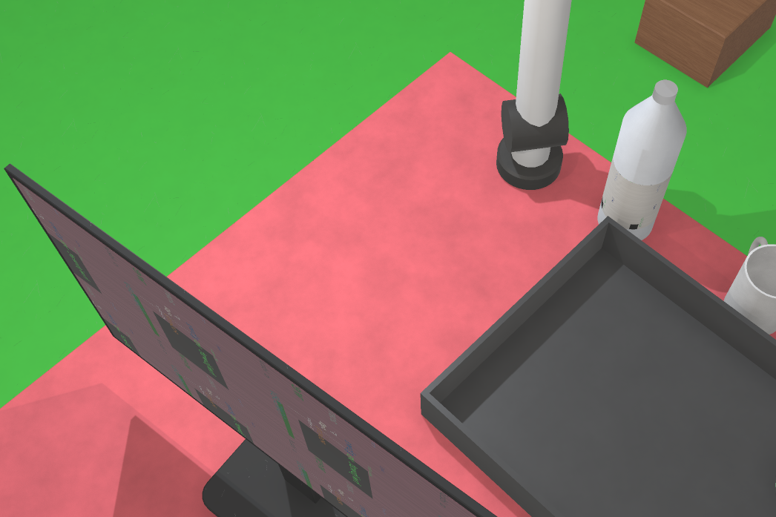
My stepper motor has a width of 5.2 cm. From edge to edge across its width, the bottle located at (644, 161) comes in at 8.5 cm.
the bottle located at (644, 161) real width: 8.5 cm
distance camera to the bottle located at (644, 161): 129.4 cm
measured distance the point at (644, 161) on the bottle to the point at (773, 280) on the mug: 29 cm
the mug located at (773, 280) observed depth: 139.4 cm
